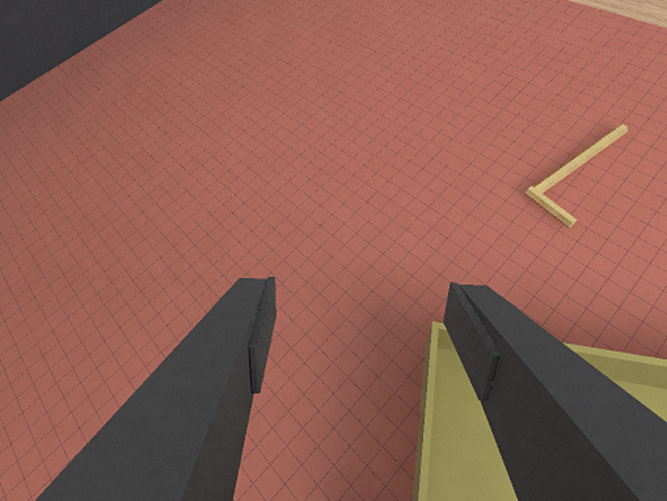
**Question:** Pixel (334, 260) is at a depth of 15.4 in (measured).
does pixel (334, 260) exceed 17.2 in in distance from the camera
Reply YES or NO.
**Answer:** NO

